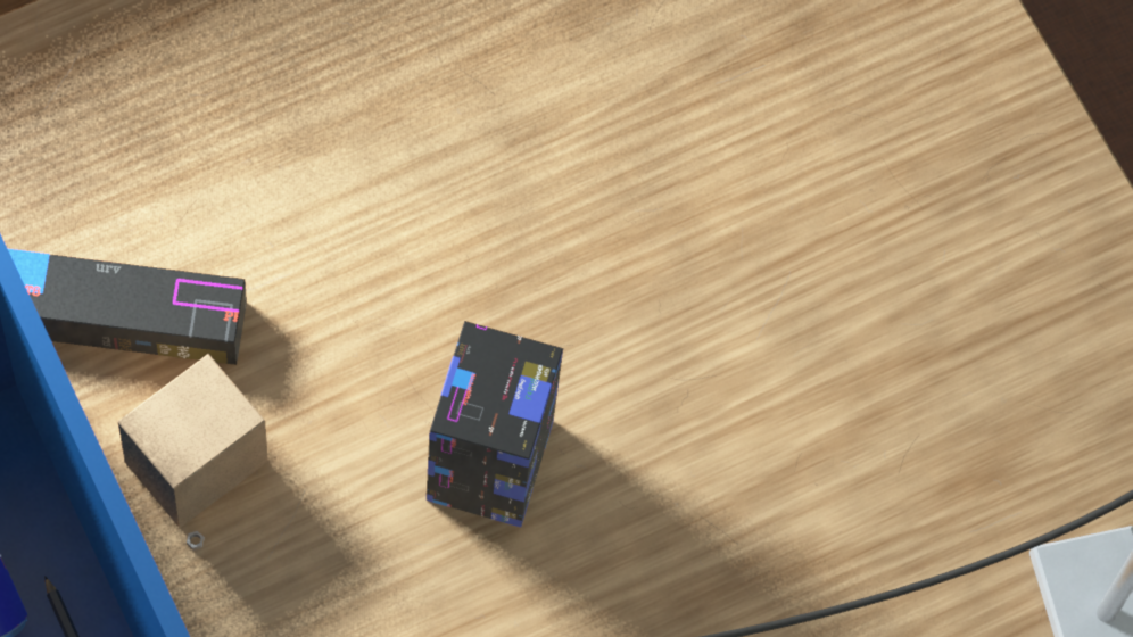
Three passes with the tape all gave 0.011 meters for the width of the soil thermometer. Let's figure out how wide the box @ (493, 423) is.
0.07 meters.

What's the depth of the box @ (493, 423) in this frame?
2.18 meters.

